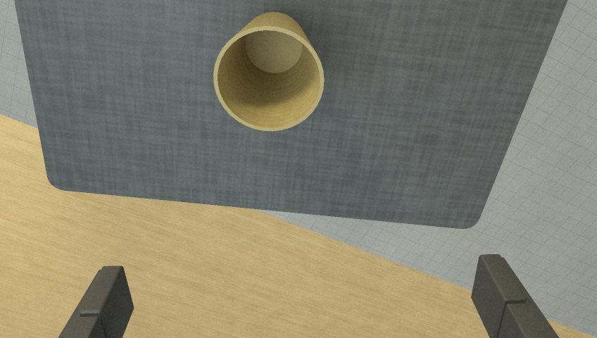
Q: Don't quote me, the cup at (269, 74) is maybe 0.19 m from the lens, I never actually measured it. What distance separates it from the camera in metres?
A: 0.436 m
